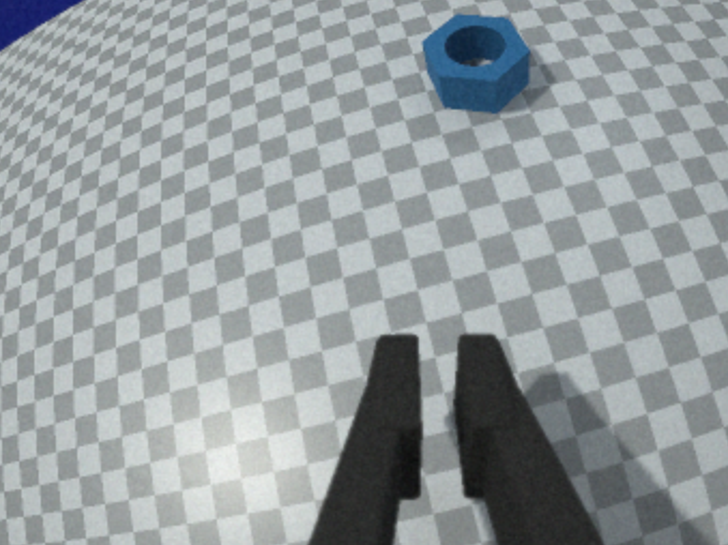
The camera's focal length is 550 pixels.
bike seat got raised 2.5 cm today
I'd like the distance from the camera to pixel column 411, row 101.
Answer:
23 cm
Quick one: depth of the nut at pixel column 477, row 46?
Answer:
22.5 cm
